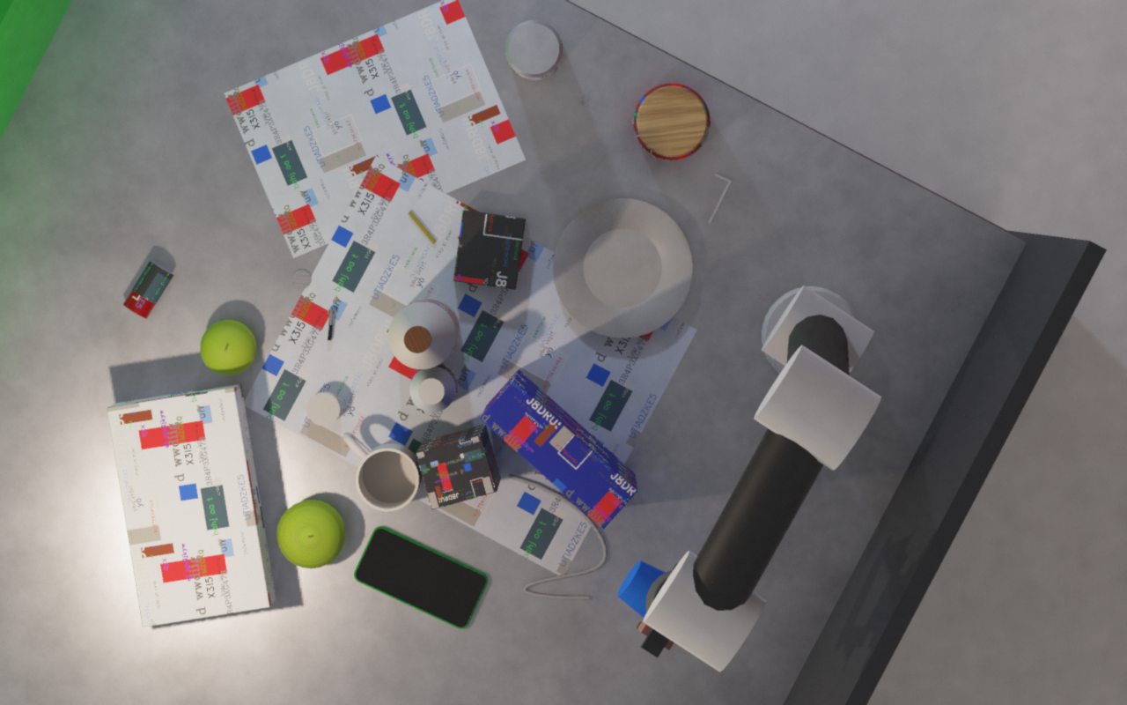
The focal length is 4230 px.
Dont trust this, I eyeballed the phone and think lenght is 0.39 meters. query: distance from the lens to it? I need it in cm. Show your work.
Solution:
Real size ≈ 14.7 cm
Endpoints: (363, 550), (477, 603)
Size in pixels = sqrt((477 - 363)^2 + (603 - 550)^2) = 126 px
Depth = focal length * real size / size in pixels = 4230 * 14.7 / 126 = 493.5 cm
